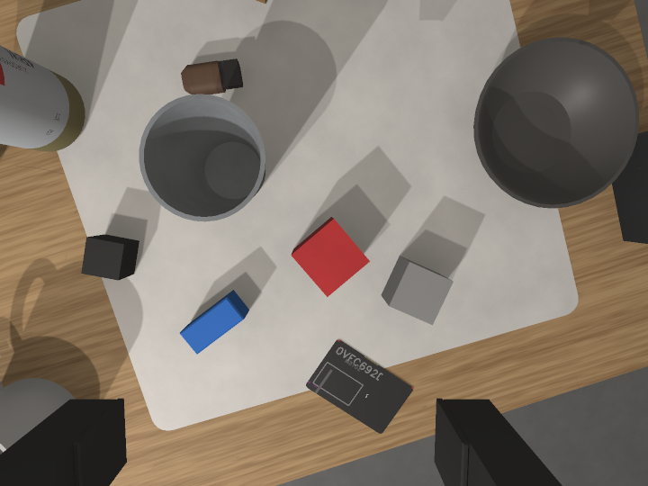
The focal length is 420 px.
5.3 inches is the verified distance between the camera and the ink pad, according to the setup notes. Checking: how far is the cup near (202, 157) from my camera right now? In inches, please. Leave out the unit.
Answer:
13.7
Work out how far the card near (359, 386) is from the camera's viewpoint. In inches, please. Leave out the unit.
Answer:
15.2
